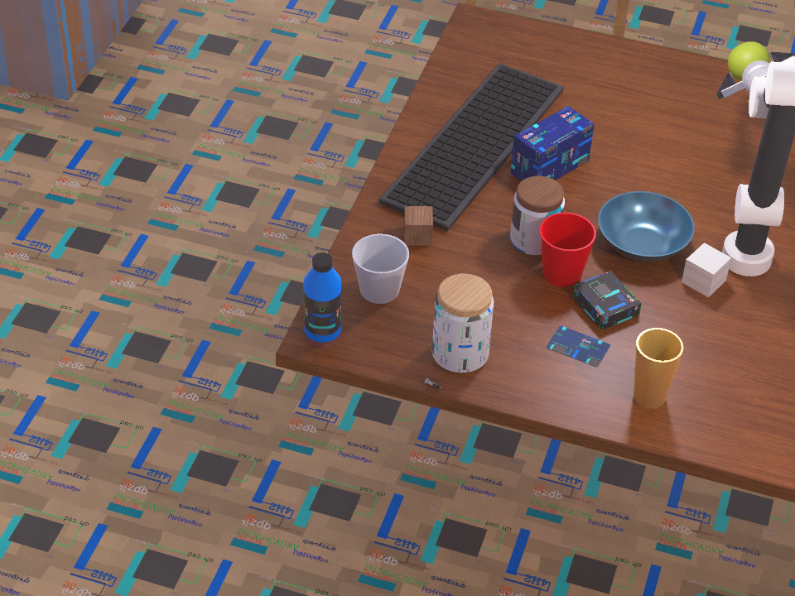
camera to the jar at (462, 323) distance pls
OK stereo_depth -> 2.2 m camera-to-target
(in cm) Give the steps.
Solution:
Depth: about 220.0 cm (your figure)
There's nothing to calculate: the depth is 220.0 cm.
